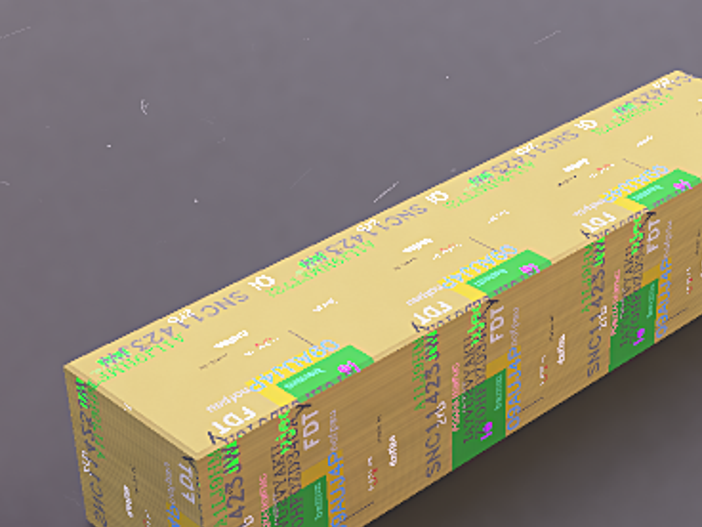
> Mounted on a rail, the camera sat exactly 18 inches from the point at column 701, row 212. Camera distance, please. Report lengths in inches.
18
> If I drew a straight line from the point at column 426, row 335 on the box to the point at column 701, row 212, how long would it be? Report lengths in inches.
4.2
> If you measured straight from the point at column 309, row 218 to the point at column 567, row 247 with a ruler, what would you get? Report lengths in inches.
5.2
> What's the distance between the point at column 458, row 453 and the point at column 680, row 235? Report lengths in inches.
3.6
